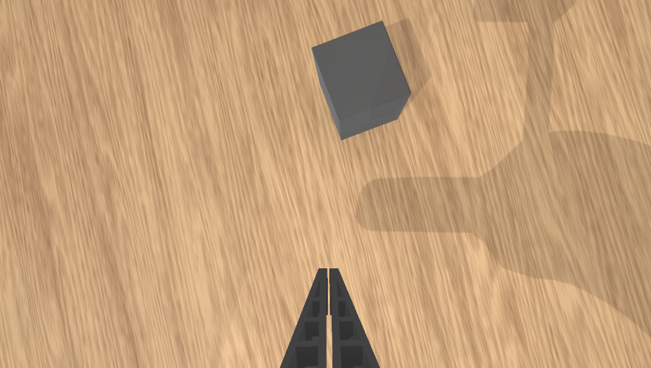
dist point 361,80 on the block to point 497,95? 117 millimeters
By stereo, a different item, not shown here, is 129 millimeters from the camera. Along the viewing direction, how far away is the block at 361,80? 210 millimeters
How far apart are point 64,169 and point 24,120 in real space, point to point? 51 millimeters
